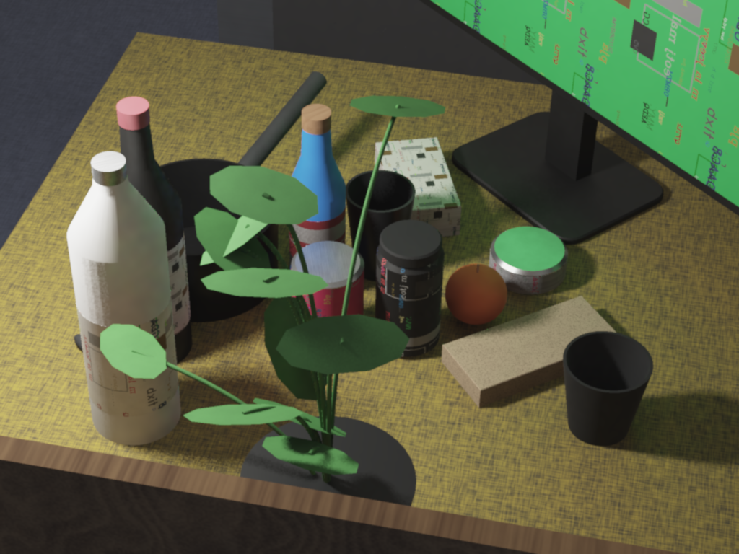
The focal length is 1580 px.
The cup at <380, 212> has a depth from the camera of 1.66 m.
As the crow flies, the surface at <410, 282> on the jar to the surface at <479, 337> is 0.11 m.
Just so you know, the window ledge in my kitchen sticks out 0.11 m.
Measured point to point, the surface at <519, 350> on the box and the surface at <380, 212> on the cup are 0.21 m apart.
